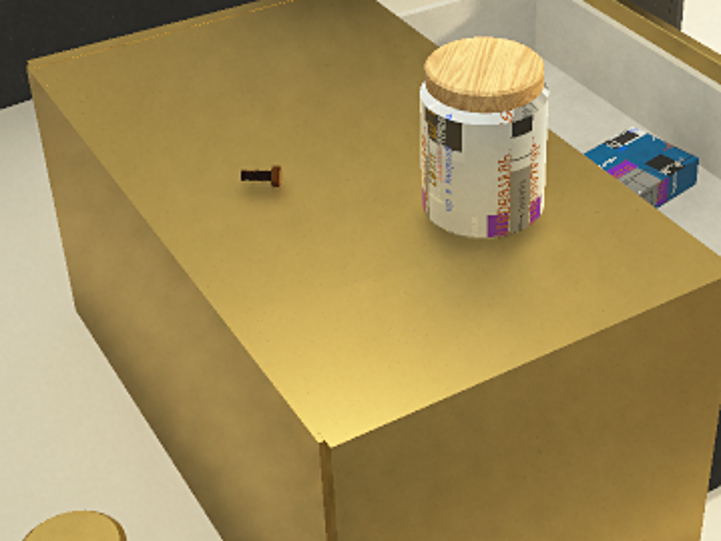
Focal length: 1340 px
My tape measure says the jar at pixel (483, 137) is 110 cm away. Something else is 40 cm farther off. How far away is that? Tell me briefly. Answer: That would be 150 cm.
